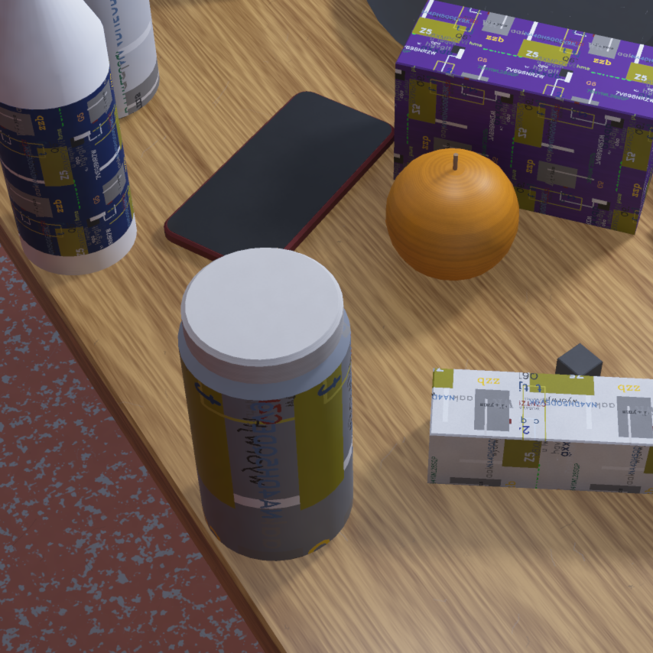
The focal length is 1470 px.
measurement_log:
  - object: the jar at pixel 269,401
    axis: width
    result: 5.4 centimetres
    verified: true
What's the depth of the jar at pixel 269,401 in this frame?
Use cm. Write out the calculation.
Physical size ≈ 5.4 cm (as stated)
Endpoints: (187, 406), (351, 402)
Apparent size = √((351 - 187)² + (406 - 402)²) = 164 px
Depth = focal length · physical size / apparent size = 1470 · 5.4 / 164 = 48.4 cm
